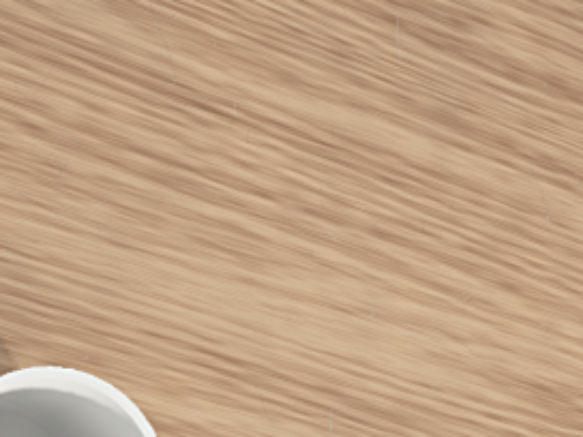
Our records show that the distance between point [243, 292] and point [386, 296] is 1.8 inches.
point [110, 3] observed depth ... 12.4 inches
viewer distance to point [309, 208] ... 12.8 inches
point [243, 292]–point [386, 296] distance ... 1.8 inches
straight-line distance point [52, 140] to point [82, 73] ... 0.9 inches
